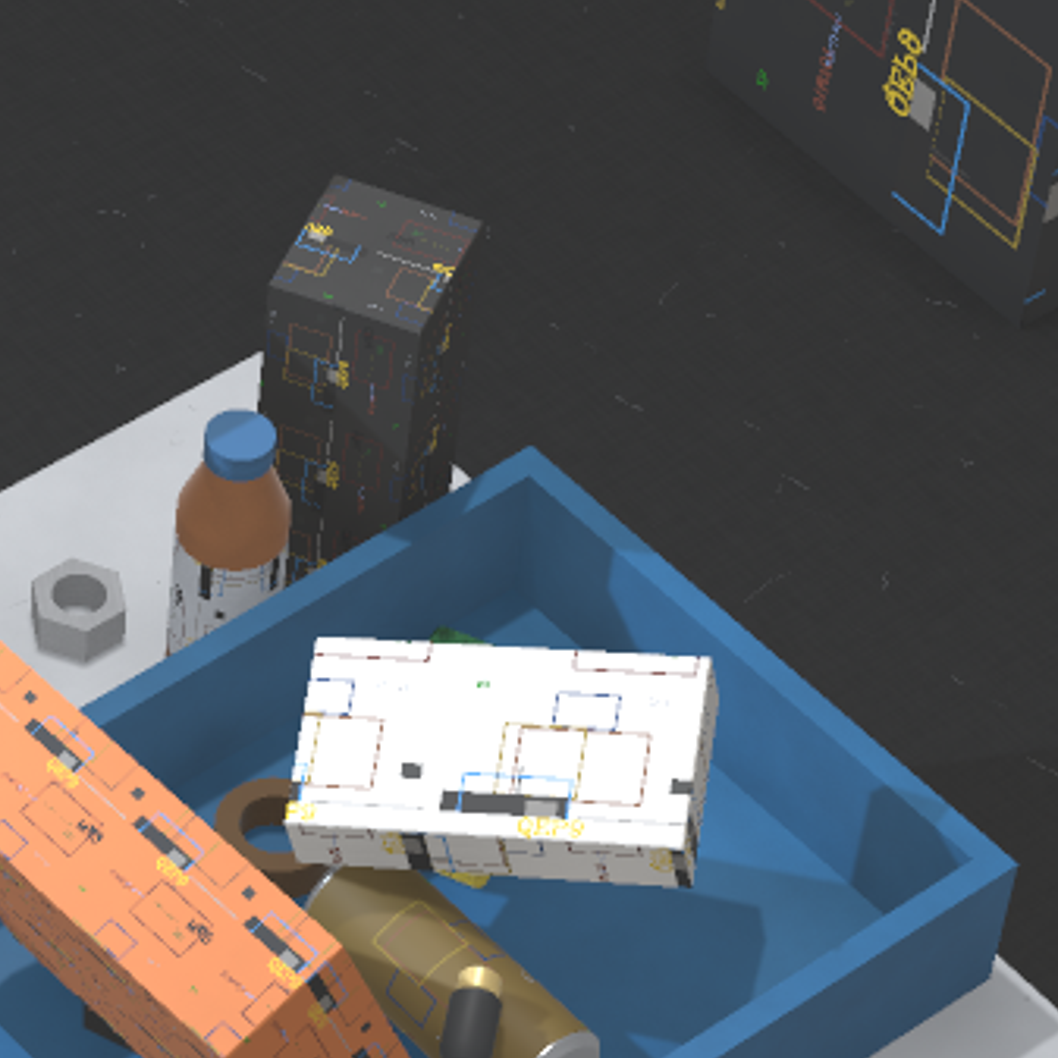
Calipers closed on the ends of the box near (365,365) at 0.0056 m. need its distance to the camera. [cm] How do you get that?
0.0056 m can't be right, so I'll go by the picture.
Real span: about 16.5 cm
Edges: (338, 557), (384, 192)
Span in the image = sqrt((384 - 338)^2 + (557 - 192)^2) = 368 px
Focal length: about 6180 px
Distance = focal length * real span / span in the image = 6180 * 16.5 / 368 = 277.1 cm
